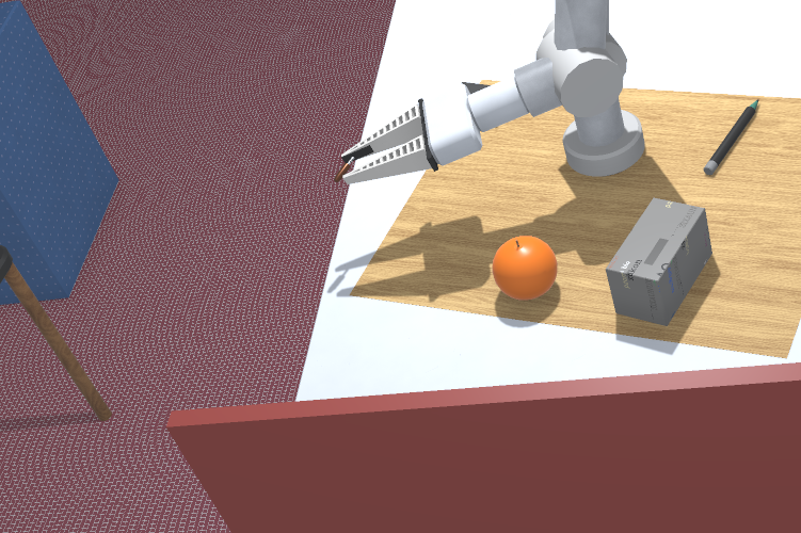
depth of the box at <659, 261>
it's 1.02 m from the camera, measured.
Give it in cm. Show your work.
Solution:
Distance ~ 102.0 cm (your figure)
No estimate is needed, so the answer is 102.0 cm.
